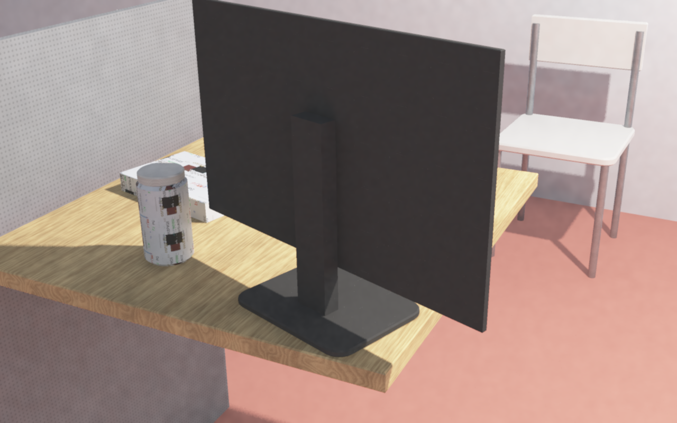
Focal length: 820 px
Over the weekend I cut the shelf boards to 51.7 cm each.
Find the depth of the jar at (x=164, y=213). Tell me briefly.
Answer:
Depth: 122.7 cm.
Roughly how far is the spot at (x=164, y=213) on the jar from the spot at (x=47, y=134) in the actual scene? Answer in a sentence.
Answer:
I'd say 42.1 cm.
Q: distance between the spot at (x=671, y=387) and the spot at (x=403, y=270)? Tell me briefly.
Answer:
165.7 cm
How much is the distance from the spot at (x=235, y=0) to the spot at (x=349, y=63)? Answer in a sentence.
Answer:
They're about 326.3 cm apart.
